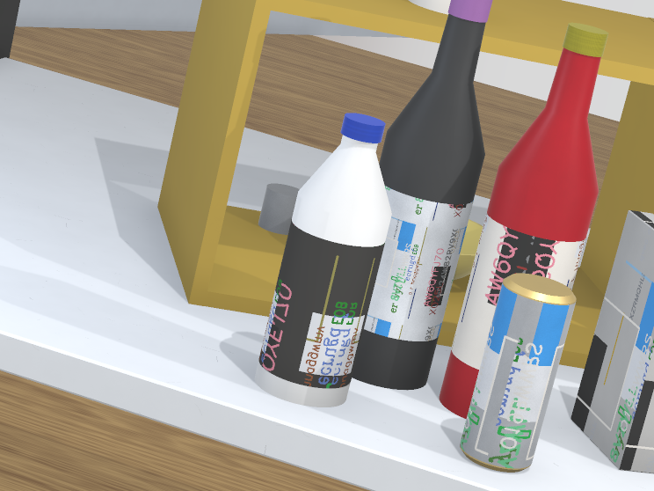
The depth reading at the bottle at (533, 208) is 1.62 m.
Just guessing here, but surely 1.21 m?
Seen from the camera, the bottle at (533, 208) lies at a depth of 1.62 m.
